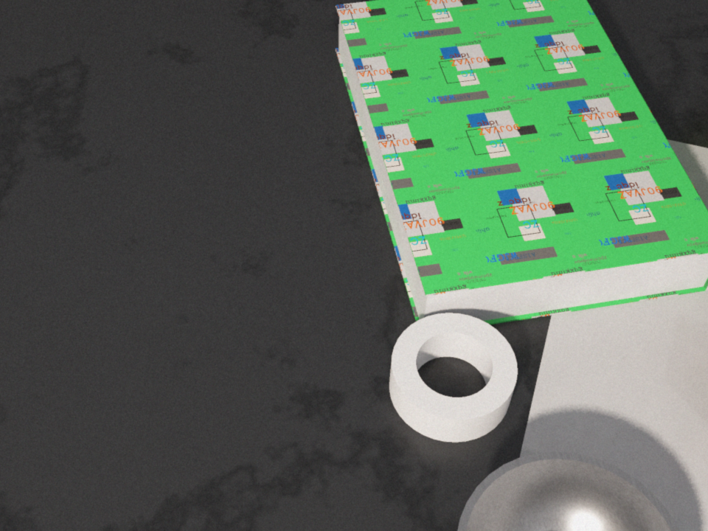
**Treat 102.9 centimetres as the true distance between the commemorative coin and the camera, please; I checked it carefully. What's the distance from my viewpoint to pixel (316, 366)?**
41.9 centimetres or so.

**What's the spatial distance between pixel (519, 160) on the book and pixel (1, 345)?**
I get 25.4 centimetres.

